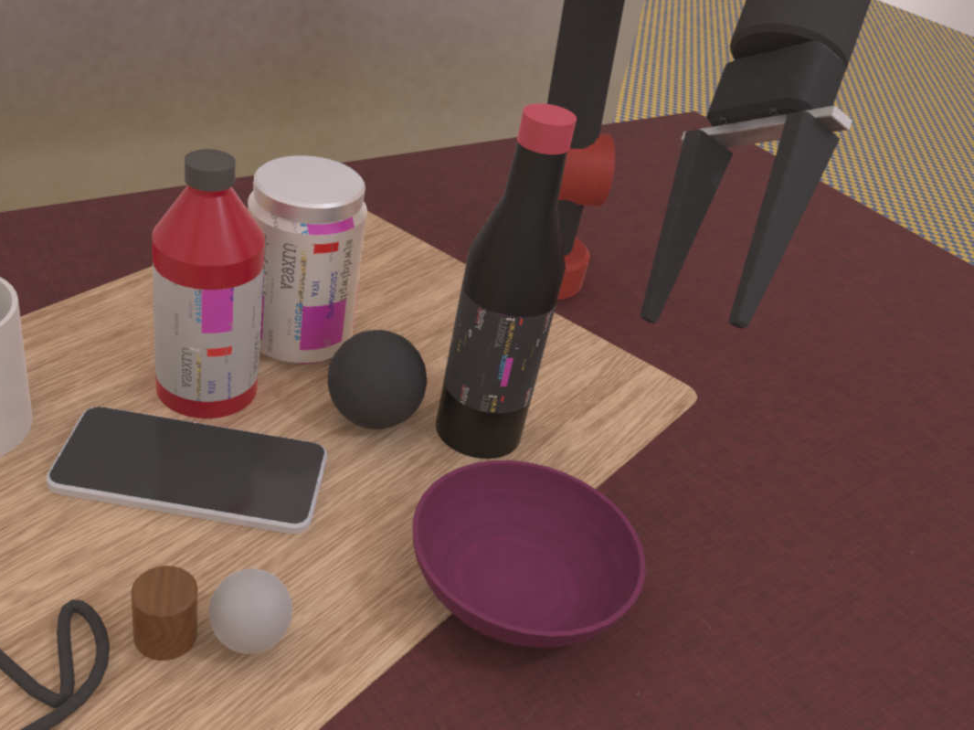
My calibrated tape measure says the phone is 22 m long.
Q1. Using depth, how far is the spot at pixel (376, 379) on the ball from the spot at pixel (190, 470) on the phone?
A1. roughly 0.129 m

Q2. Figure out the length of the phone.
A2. It looks closer to 0.16 m, so I'd double-check that 22 m.

